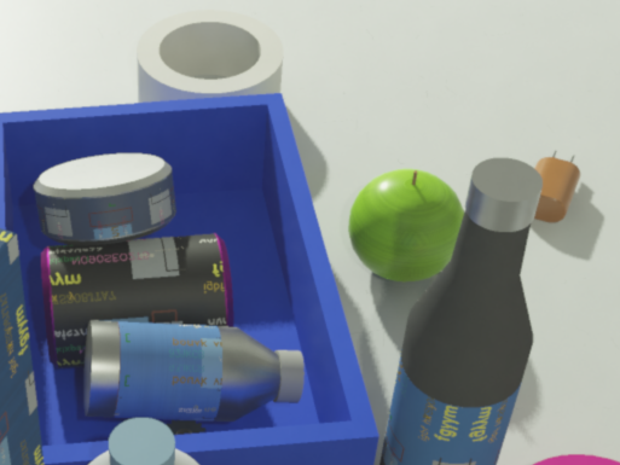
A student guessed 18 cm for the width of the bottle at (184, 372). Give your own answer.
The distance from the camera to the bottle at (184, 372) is 69 cm.
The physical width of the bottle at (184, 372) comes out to 5 cm.
